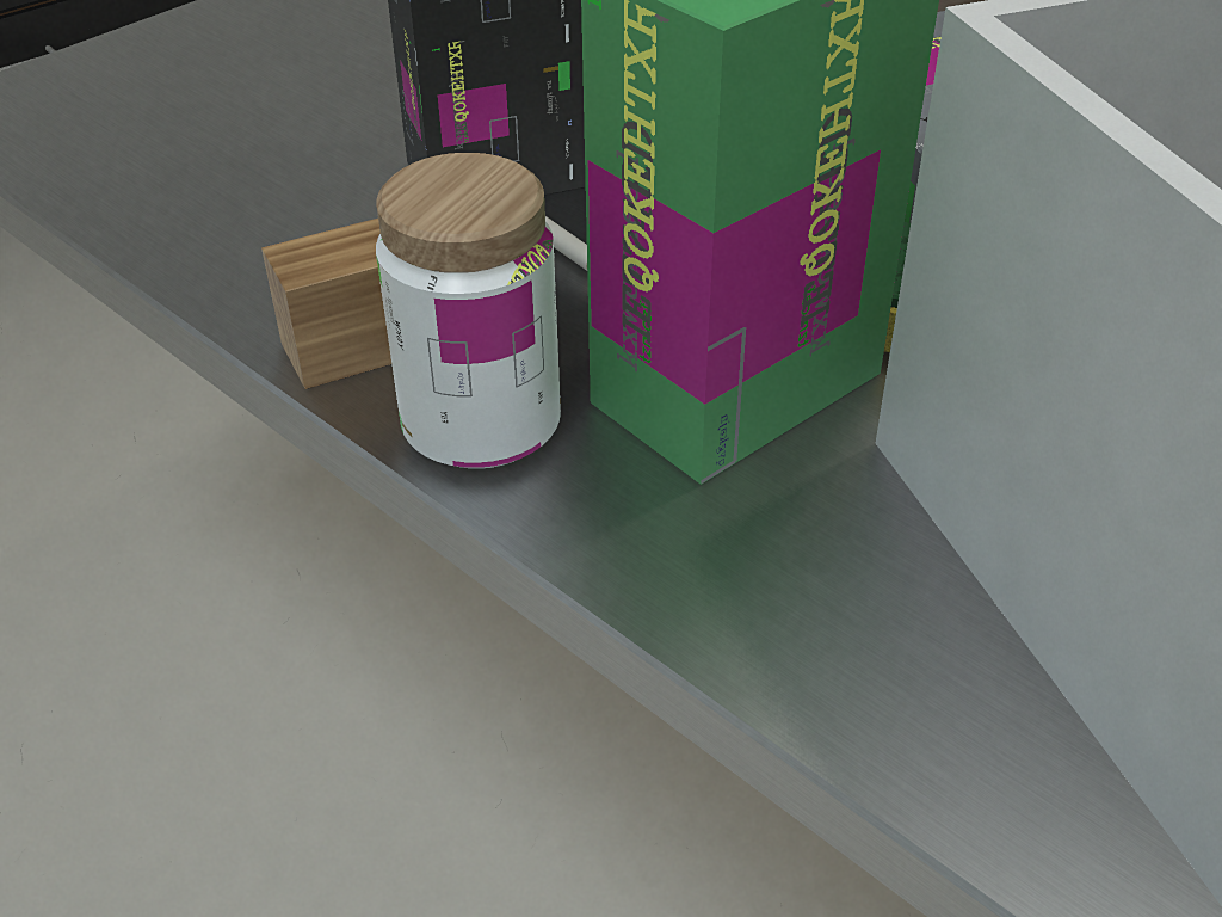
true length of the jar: 11.2 cm
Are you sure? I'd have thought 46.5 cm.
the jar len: 11.2 cm
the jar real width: 5.8 cm
